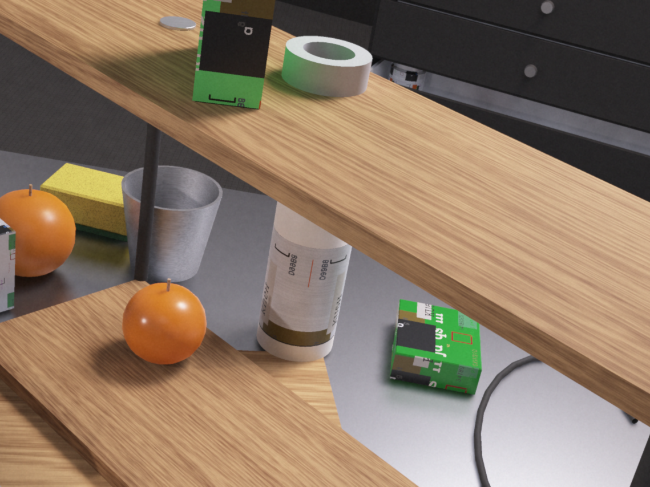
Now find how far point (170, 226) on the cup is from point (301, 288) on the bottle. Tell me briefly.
~14.4 cm
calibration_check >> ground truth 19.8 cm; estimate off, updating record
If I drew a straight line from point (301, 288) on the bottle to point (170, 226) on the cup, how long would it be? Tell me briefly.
You said it's 19.8 cm.
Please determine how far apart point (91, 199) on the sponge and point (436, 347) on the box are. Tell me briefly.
48.3 cm
